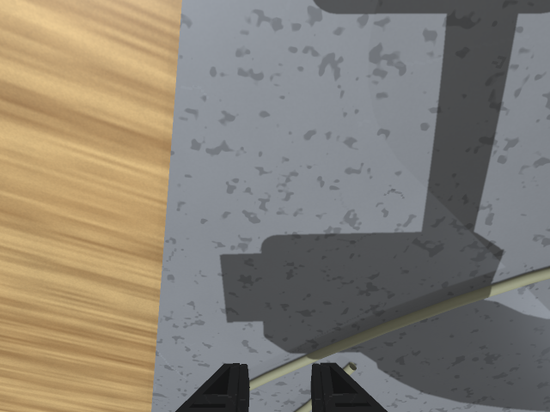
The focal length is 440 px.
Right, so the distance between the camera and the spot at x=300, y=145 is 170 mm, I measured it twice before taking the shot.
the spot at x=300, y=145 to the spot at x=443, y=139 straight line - 55 mm
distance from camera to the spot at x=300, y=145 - 170 mm
